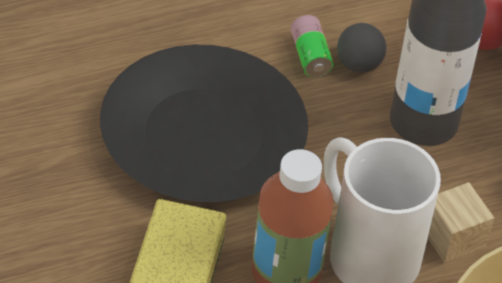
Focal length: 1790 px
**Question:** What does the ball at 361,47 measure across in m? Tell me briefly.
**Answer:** I'd estimate 0.04m.

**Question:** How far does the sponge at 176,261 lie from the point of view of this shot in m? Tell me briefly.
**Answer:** I'd say 1.36m.

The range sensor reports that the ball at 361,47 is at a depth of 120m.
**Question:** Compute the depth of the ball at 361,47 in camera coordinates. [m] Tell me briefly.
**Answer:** Roughly 1.52m. The 120m figure must have the wrong number or unit.

